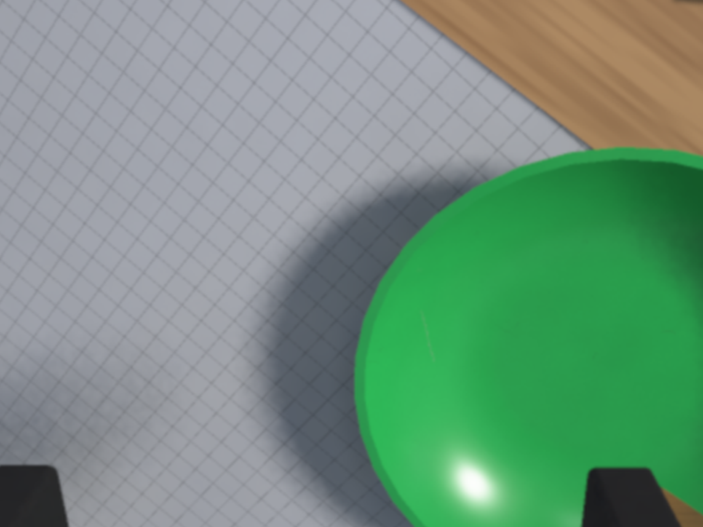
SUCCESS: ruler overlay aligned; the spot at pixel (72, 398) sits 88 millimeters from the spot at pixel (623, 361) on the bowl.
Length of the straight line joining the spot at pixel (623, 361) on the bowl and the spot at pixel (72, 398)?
88 millimeters.
